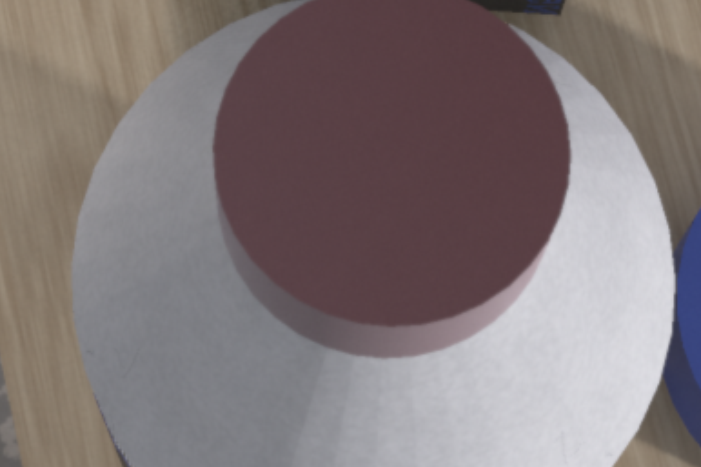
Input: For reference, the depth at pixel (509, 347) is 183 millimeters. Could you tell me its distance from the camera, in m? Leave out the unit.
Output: 0.183
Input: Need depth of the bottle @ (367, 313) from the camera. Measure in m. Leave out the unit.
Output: 0.165
